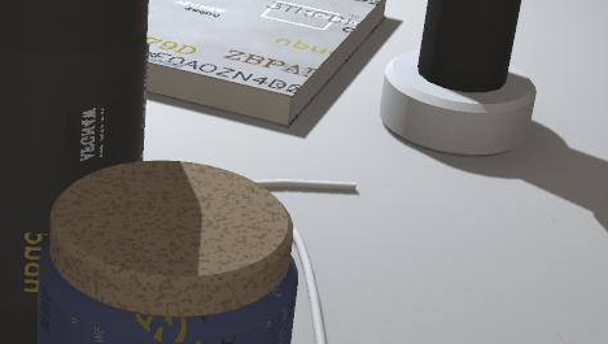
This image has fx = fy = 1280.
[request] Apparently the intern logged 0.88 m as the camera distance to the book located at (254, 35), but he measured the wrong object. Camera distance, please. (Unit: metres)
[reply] 0.843 m
